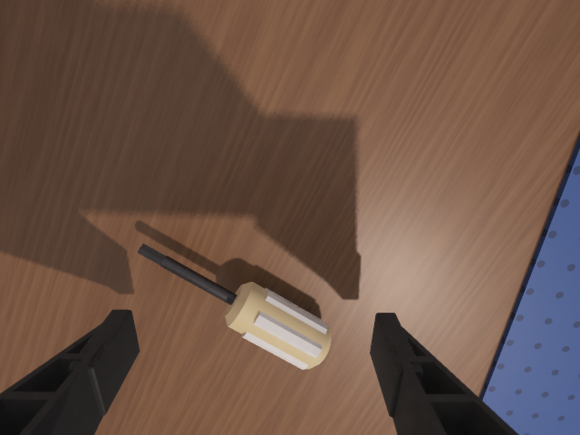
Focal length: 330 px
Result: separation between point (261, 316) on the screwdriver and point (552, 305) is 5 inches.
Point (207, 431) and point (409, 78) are 7 inches apart.
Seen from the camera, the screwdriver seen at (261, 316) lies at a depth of 5 inches.
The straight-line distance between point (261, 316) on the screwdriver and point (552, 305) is 5 inches.
